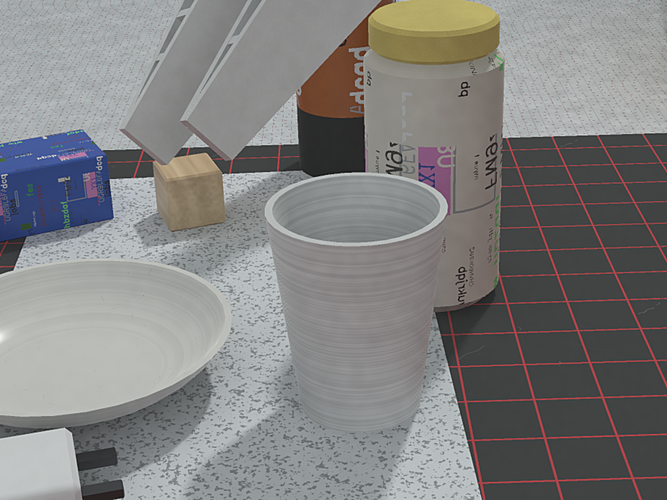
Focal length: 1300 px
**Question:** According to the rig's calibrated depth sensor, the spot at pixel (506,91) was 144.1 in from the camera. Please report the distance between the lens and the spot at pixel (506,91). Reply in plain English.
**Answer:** It's 144.1 in.

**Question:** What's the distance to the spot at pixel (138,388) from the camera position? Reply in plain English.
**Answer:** 21.9 in.

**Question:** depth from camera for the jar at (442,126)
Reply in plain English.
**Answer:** 22.5 in from the camera.

